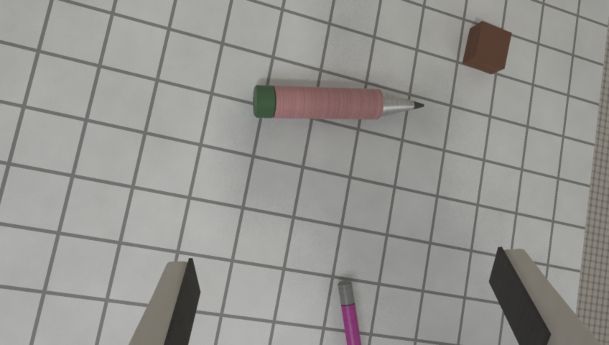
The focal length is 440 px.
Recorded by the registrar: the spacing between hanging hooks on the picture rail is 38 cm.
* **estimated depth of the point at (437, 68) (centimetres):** 30
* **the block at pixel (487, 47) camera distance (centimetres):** 29
